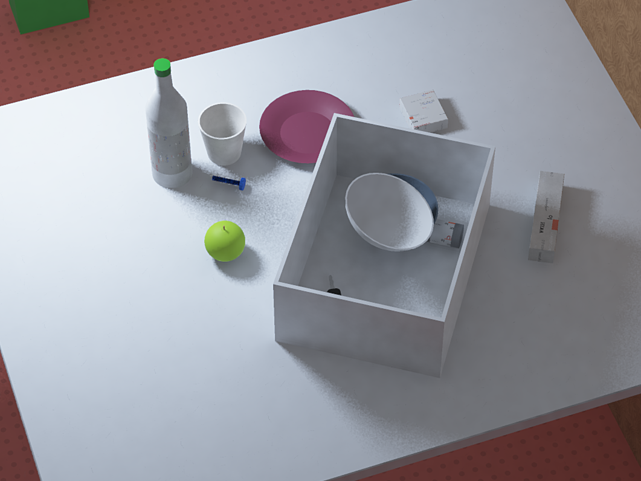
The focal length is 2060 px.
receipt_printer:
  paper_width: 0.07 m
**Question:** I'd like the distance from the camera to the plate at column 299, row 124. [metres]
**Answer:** 3.95 m.

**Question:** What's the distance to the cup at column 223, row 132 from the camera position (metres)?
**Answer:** 3.91 m.

